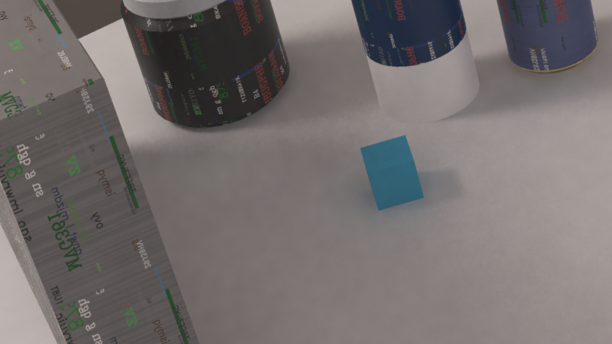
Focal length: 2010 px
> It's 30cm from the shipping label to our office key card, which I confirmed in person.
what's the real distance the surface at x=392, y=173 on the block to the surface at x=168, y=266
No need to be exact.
Roughly 20cm.
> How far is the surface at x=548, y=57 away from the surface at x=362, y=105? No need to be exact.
Looks like 11cm.
